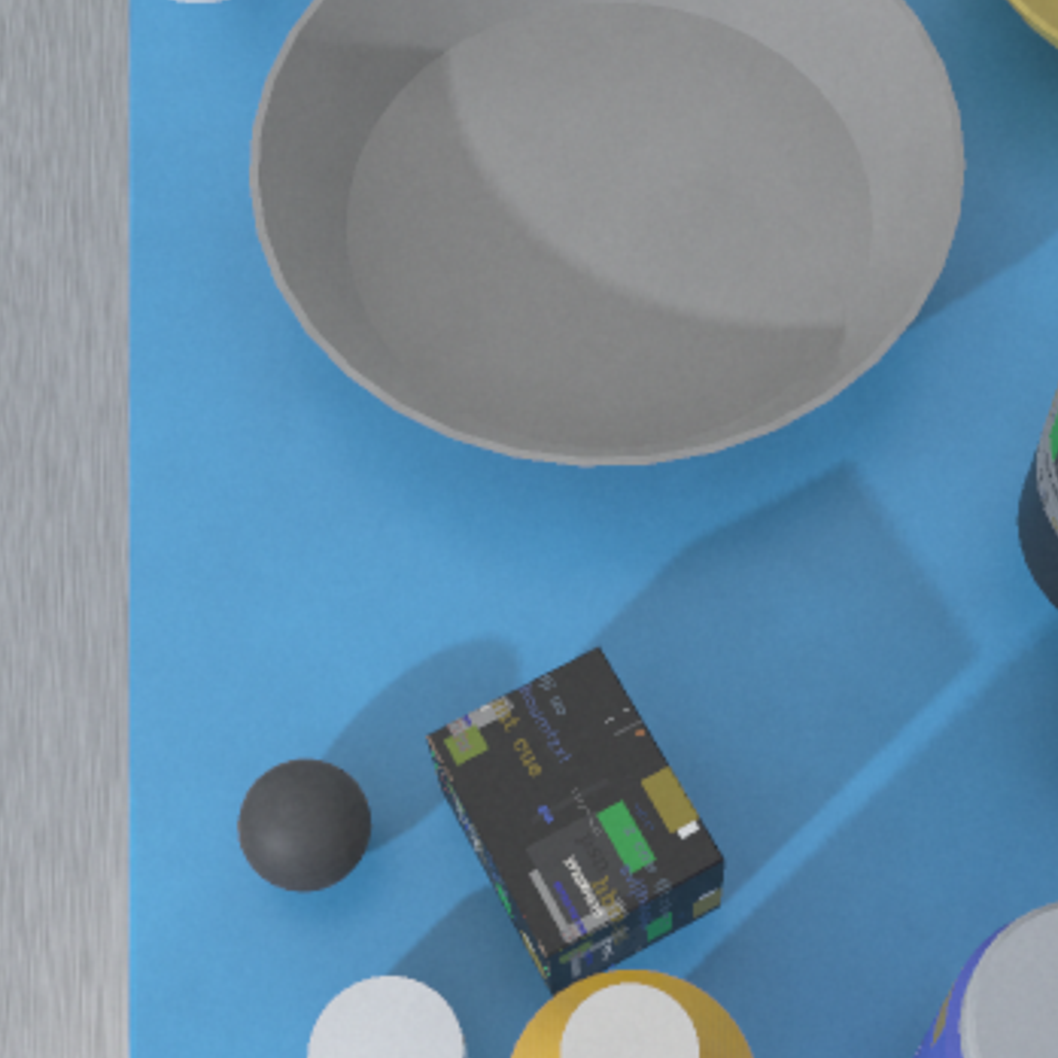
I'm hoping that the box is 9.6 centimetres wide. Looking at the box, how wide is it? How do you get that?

Depth ≈ 61.6 cm
Opposite edges: (484, 870), (671, 769)
Apparent span = √((671 - 484)² + (870 - 769)²) = 213 px
Focal length ≈ 2150 px
Real span = depth · apparent span / focal length = 61.6 · 213 / 2150 = 6.1 cm
